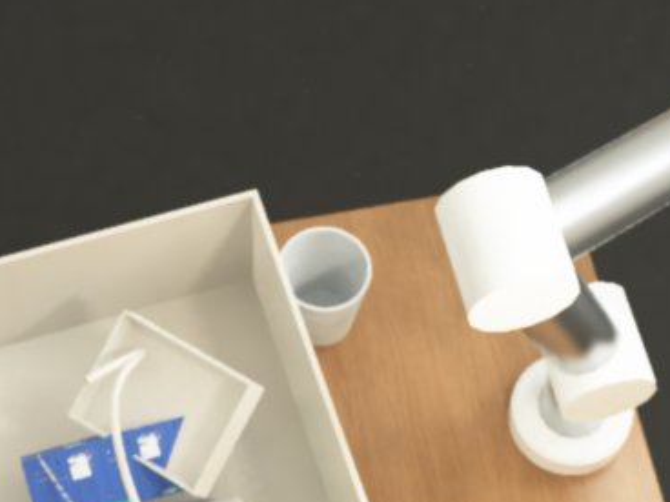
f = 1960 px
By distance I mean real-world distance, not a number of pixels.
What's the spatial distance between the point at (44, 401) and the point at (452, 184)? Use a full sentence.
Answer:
The Euclidean distance from the point at (44, 401) to the point at (452, 184) measures 110cm.
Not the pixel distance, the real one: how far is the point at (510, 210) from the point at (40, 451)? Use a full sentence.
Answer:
The direct distance between the point at (510, 210) and the point at (40, 451) works out to 56cm.
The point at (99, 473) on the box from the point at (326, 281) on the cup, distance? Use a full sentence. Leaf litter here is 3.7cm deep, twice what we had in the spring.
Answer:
The point at (99, 473) on the box and the point at (326, 281) on the cup are 32cm apart.
